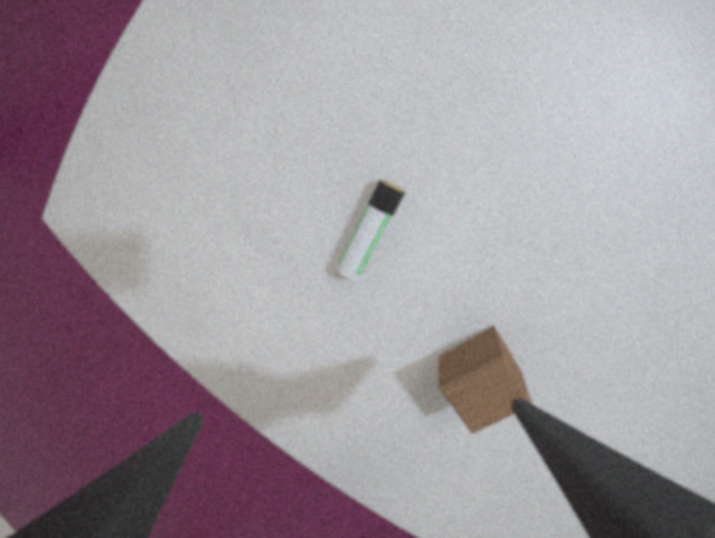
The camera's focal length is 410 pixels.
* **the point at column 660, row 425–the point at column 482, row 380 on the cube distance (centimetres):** 16
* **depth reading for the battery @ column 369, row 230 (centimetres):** 19
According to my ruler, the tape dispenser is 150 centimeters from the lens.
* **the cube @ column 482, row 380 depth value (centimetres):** 18
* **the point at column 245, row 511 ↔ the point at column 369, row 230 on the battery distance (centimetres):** 144
